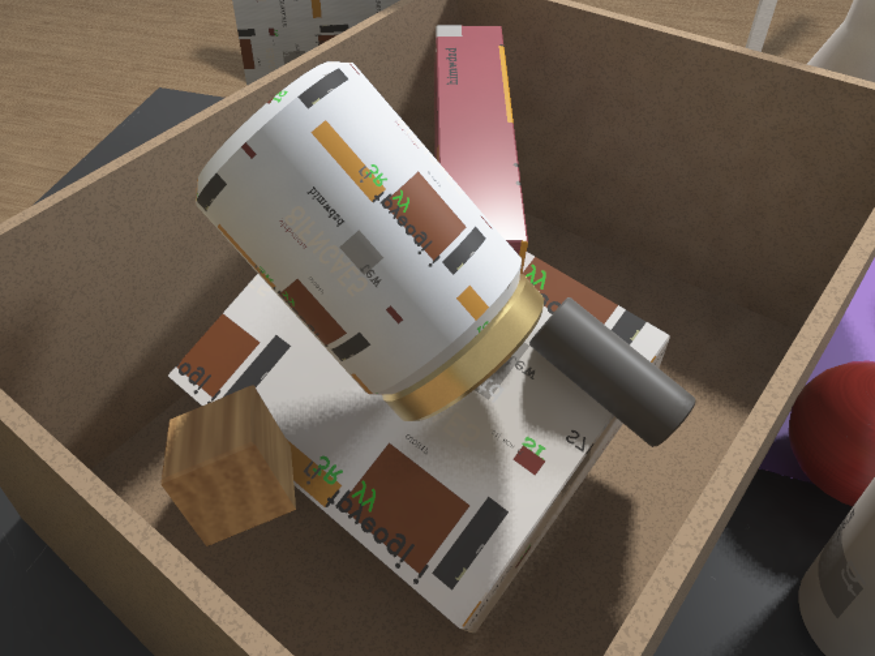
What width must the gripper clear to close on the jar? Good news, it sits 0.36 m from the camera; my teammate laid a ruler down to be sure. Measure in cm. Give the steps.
Depth = 36.0 cm (from the question)
Opposite edges: (295, 314), (449, 176)
Size in the image = √((449 - 295)² + (314 - 176)²) = 207 px
Focal length ≈ 780 px
Real size = depth · size in the image / focal length = 36.0 · 207 / 780 = 9.6 cm
